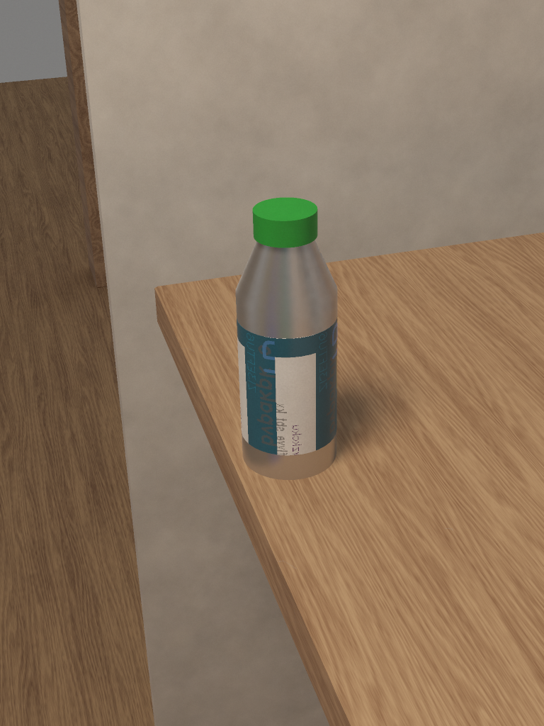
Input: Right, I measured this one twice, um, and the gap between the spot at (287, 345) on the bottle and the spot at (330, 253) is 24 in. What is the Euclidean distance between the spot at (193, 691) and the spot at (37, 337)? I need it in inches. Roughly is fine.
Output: 72 in.
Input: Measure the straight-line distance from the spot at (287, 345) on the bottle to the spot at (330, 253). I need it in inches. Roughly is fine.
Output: 24 in.
